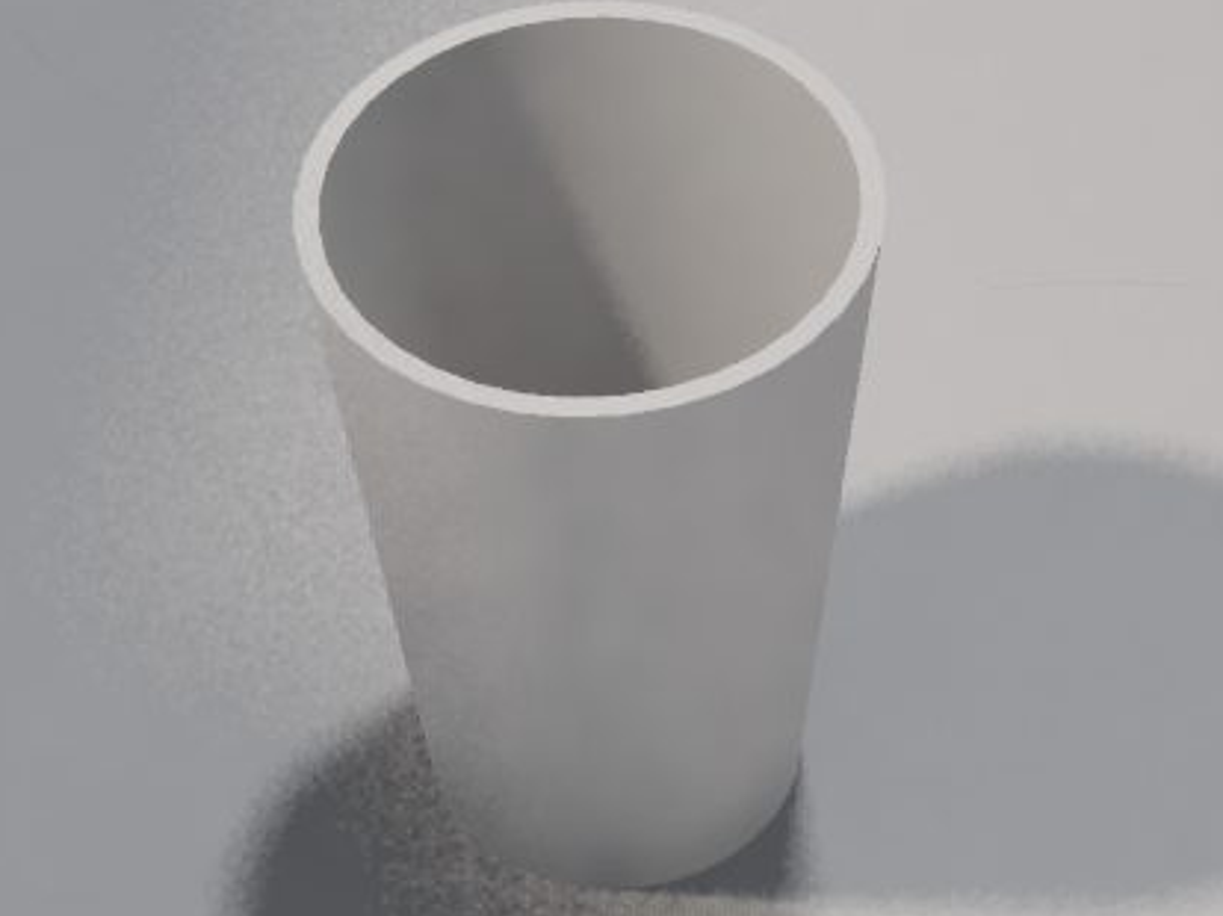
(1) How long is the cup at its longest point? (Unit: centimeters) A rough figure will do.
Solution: Approximately 12 centimetres.
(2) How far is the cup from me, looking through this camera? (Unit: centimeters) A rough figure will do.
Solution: 58 centimetres, roughly.
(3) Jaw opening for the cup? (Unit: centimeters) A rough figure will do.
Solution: Probably around 6 centimetres.
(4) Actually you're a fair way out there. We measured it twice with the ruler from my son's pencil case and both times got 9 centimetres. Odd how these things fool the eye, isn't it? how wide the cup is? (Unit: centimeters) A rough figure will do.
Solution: 9 centimetres
